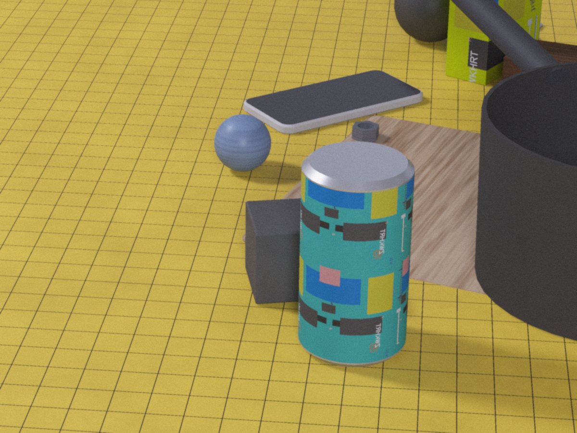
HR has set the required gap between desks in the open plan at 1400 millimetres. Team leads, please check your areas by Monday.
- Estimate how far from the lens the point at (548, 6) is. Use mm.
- It's 1615 millimetres away.
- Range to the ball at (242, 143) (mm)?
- The ball at (242, 143) sits about 1229 millimetres away.
